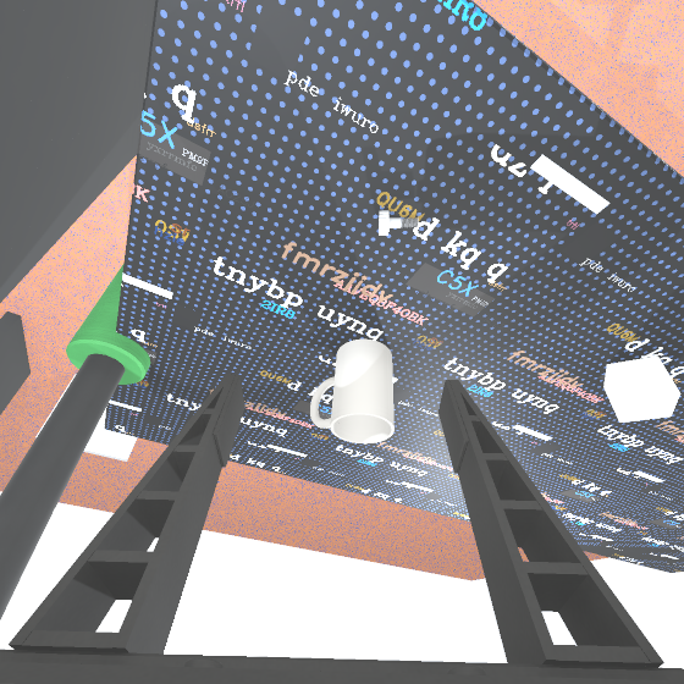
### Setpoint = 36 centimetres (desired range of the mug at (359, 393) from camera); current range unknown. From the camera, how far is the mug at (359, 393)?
Its depth is about 38.6 centimetres.

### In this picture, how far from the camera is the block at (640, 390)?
Its depth is about 40.8 centimetres.

